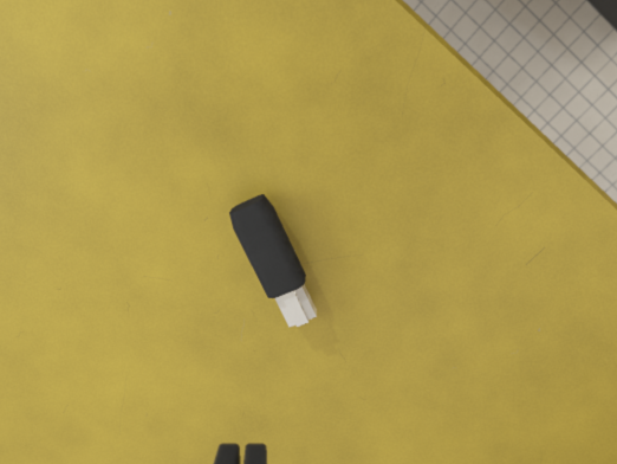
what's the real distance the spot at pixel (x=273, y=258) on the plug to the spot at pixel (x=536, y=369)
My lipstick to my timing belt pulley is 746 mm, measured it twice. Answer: About 121 mm, straight-line.
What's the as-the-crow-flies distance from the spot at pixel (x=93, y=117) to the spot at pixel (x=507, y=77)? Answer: Looks like 840 mm.
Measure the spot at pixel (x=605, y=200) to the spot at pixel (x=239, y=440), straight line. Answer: I'd say 180 mm.
